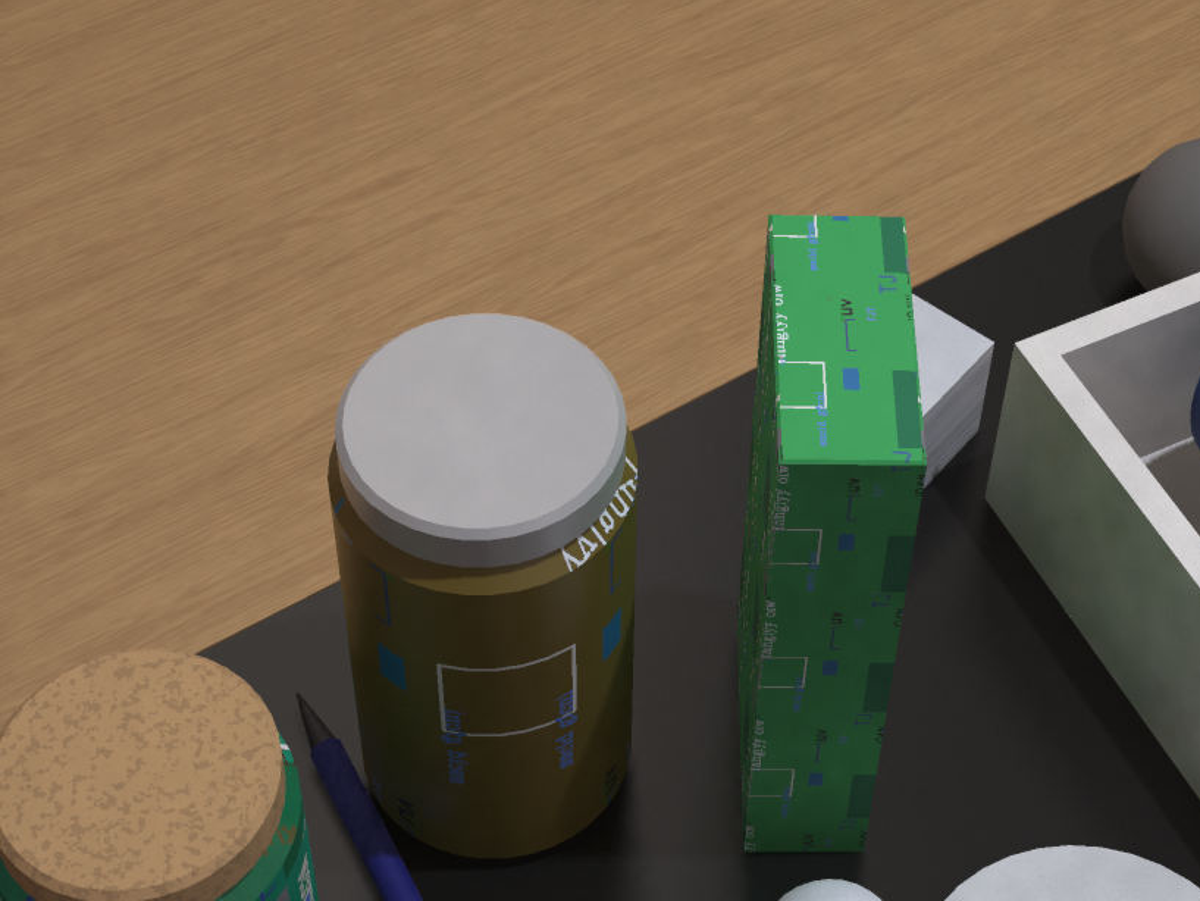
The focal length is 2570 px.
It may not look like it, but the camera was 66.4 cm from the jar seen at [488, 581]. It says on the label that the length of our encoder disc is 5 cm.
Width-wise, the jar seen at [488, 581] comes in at 7.9 cm.
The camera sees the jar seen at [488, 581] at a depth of 66.4 cm.
